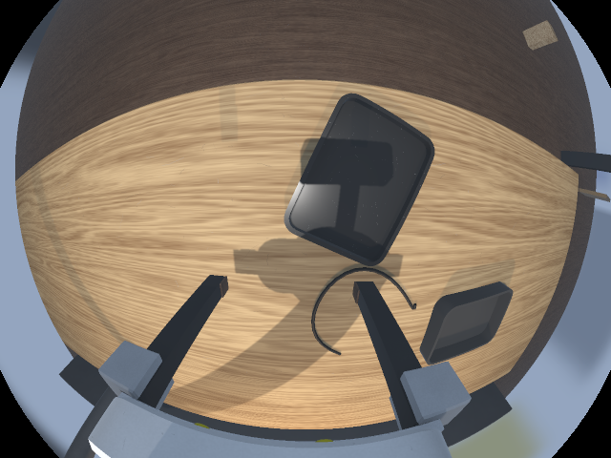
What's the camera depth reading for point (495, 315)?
25.6 cm
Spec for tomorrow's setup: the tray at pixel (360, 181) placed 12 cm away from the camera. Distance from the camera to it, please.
20.9 cm
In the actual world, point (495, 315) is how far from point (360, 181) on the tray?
37.2 cm
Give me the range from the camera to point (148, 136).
19.4 cm
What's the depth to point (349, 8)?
64.5 cm
